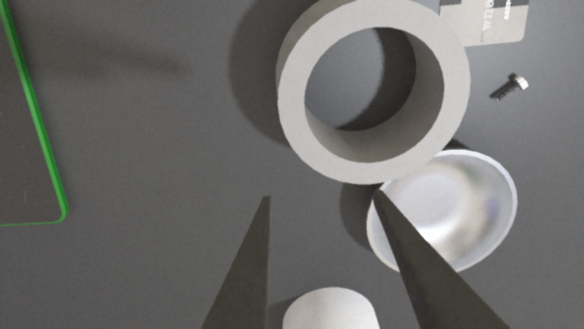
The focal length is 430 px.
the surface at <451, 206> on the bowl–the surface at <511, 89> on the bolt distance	0.093 m
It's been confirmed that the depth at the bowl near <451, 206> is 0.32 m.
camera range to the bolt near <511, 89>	0.279 m
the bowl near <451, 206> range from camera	0.32 m
